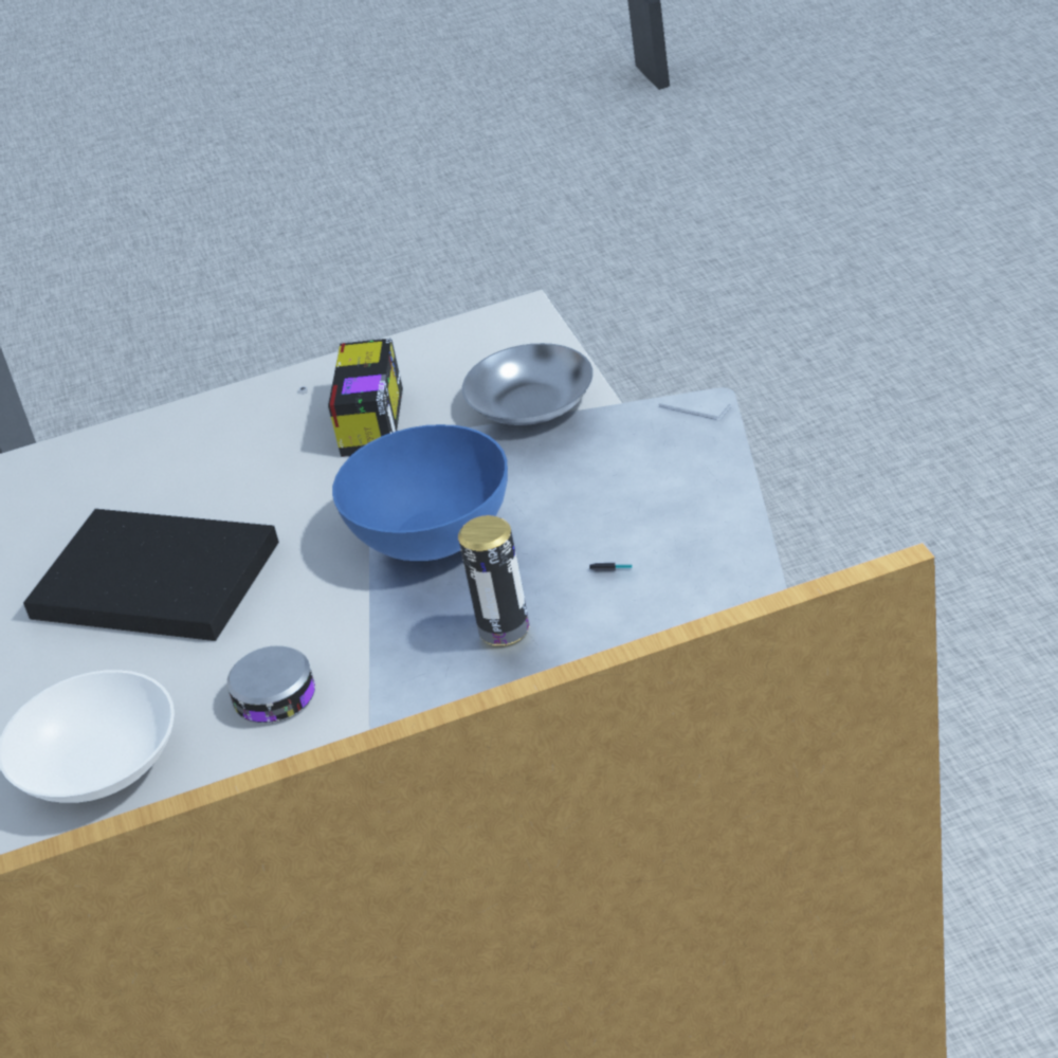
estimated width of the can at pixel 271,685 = 8 centimeters.
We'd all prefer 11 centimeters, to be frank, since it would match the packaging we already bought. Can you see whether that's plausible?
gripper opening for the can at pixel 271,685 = 8 centimeters.
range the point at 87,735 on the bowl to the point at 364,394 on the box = 53 centimeters.
